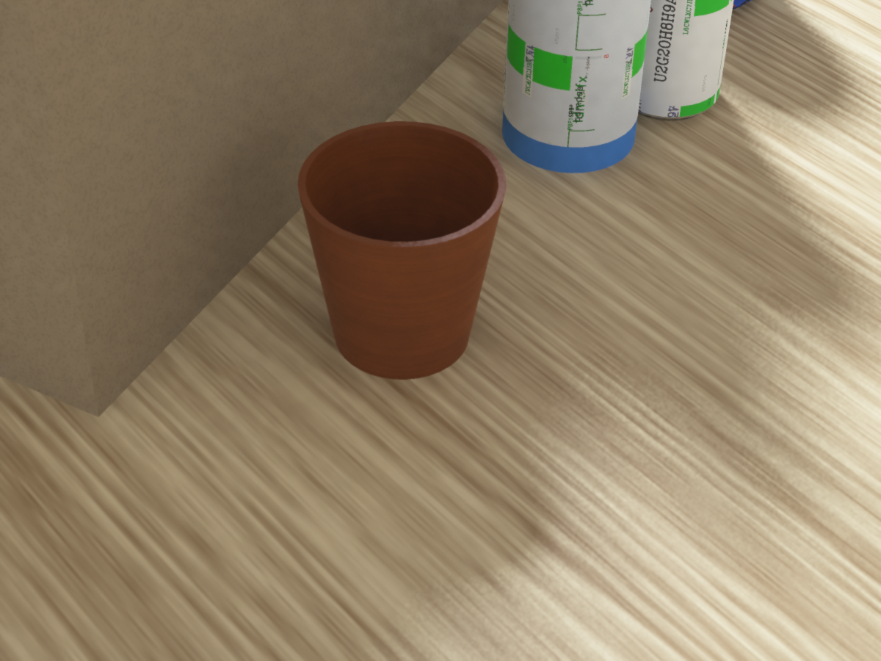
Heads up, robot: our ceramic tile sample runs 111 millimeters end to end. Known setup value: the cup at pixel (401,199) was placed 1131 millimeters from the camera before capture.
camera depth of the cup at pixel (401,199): 1131 millimeters
